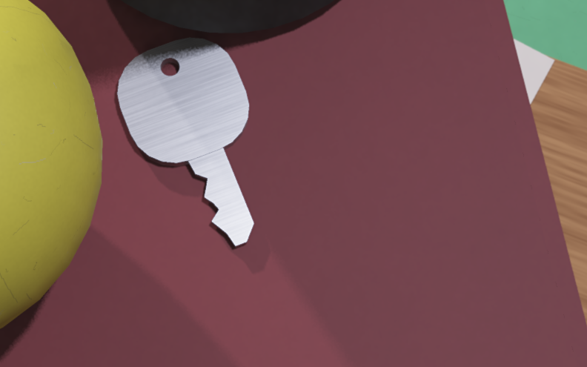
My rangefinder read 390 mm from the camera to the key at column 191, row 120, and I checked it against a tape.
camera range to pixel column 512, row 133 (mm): 396
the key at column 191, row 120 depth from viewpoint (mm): 390
